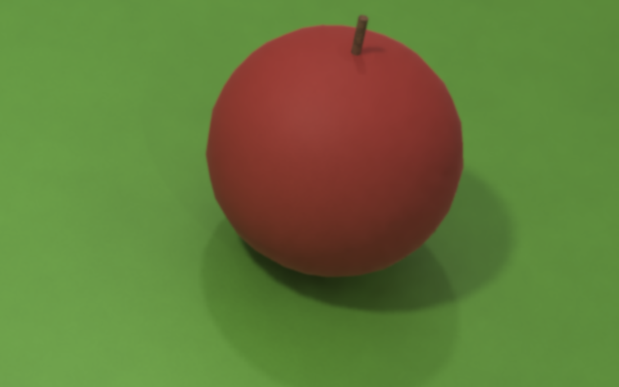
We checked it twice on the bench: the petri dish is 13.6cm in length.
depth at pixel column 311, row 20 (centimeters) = 47.3
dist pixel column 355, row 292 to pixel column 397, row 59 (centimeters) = 6.3
